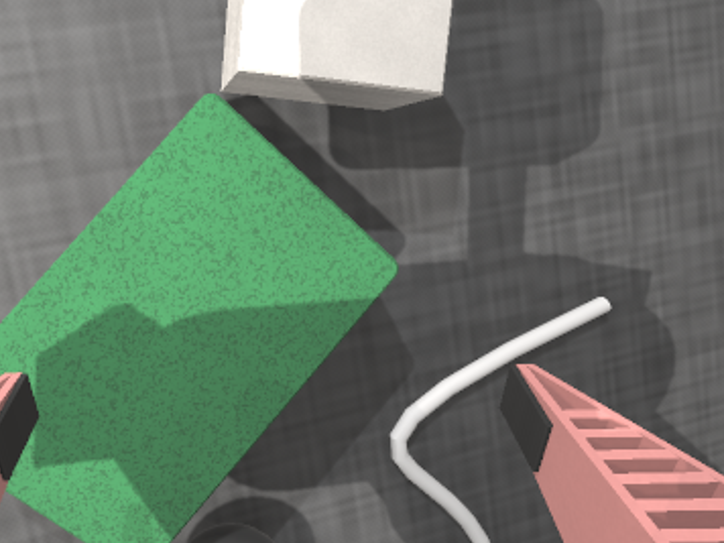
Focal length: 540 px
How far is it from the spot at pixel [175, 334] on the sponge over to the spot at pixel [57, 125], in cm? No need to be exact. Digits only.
8

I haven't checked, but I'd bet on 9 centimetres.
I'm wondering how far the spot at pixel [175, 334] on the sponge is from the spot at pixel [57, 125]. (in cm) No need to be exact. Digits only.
8

